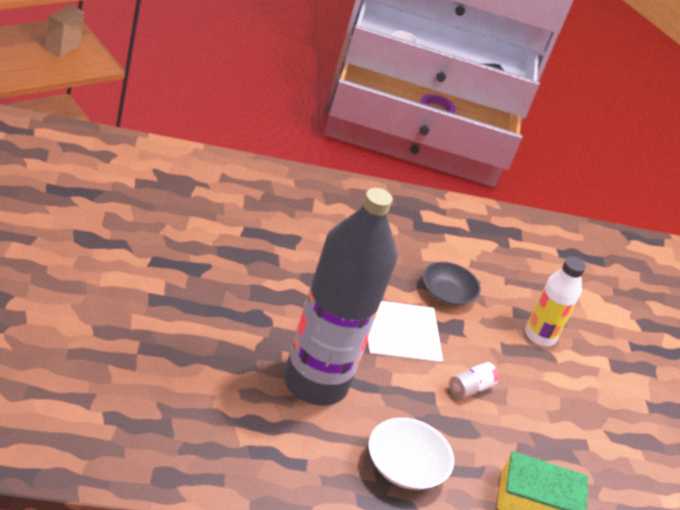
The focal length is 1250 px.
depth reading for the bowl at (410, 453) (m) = 1.56
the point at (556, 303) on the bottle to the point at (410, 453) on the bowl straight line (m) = 0.33
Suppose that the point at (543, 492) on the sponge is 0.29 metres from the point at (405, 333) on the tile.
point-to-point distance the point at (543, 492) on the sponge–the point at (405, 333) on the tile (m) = 0.29
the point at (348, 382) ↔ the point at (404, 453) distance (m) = 0.1
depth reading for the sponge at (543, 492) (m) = 1.39
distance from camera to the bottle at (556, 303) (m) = 1.58
